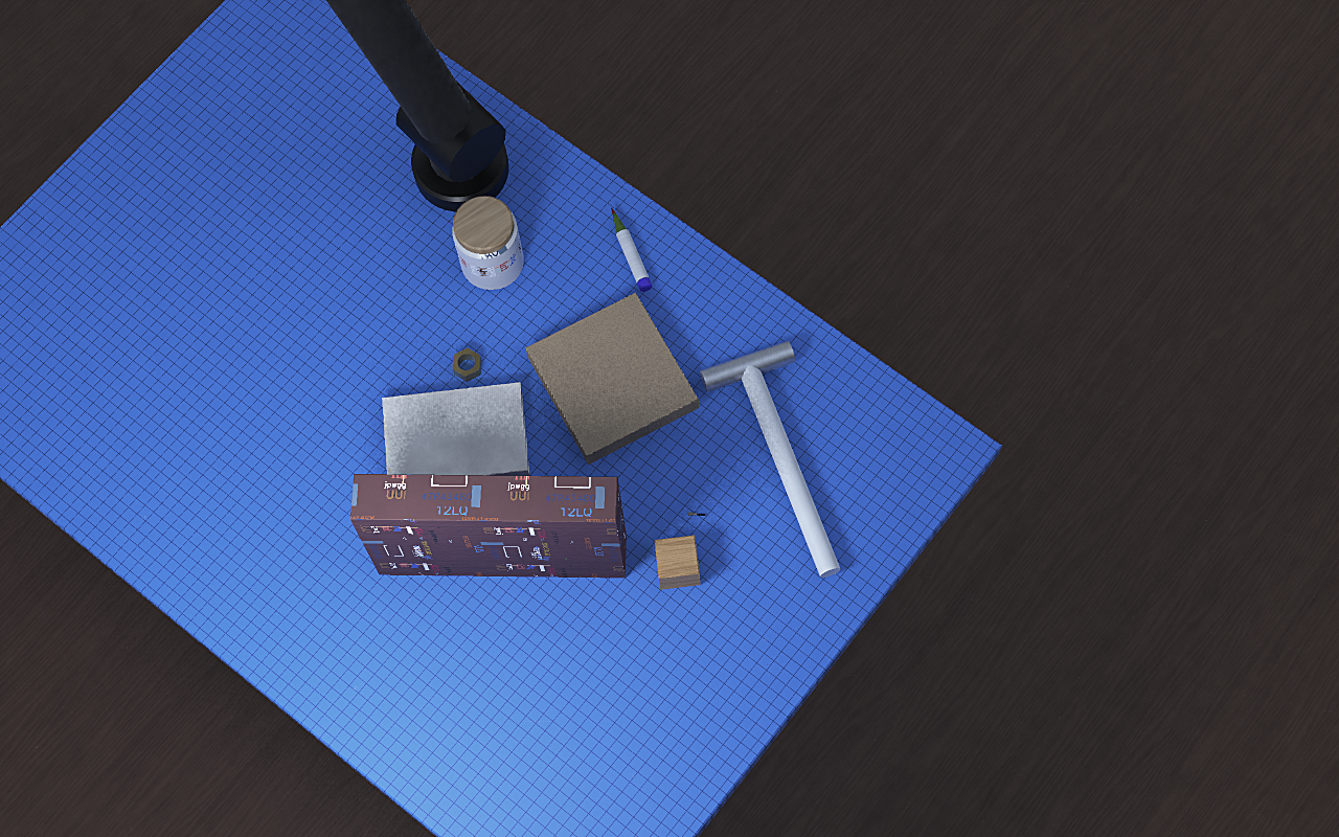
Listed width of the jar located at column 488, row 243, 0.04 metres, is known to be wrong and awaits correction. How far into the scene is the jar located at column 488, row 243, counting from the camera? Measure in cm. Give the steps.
Real span ≈ 7.3 cm
Edge pixels: (456, 249), (518, 236)
Apparent span = √((518 - 456)² + (249 - 236)²) = 63 px
Focal length ≈ 2160 px
Depth = focal length · real span / apparent span = 2160 · 7.3 / 63 = 250.3 cm
